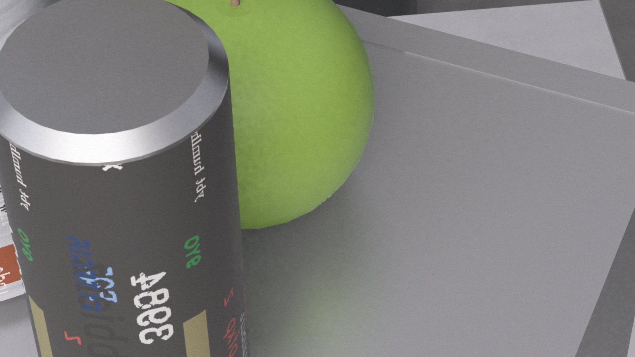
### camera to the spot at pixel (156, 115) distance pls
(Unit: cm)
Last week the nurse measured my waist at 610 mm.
34.6 centimetres

